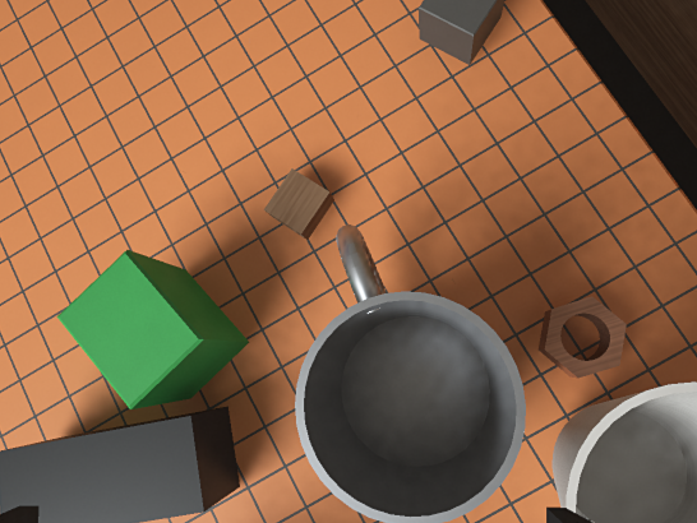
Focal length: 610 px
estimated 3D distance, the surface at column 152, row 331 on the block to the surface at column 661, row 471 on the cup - 0.23 m.
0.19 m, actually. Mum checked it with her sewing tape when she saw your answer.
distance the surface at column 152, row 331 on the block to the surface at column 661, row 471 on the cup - 0.19 m.
